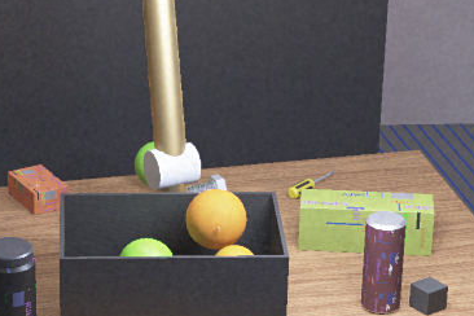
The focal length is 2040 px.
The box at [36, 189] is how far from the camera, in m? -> 3.05 m
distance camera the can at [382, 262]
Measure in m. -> 2.73 m
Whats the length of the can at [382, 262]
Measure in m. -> 0.14 m
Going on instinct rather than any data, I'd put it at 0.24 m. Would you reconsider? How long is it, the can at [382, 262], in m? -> 0.14 m
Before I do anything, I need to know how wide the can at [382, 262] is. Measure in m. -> 0.05 m
